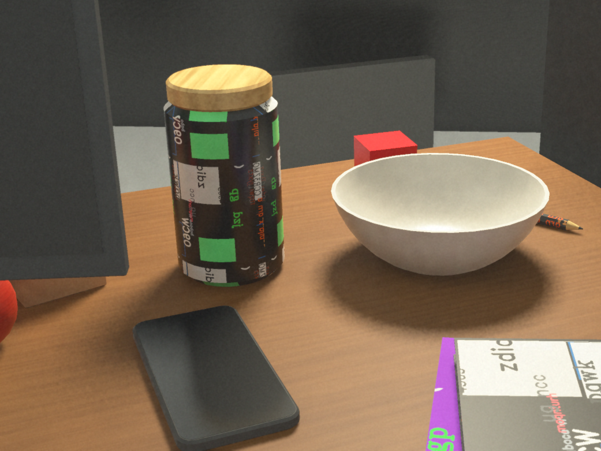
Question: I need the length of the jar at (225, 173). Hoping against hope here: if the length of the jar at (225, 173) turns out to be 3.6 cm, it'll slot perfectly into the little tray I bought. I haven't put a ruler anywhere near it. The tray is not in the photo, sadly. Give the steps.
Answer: Distance ≈ 66.9 cm
Endpoints: (218, 64), (229, 286)
Size in the image = √((229 - 218)² + (286 - 64)²) = 222 px
Focal length ≈ 960 px
Physical size = distance · size in the image / focal length = 66.9 · 222 / 960 = 15.5 cm
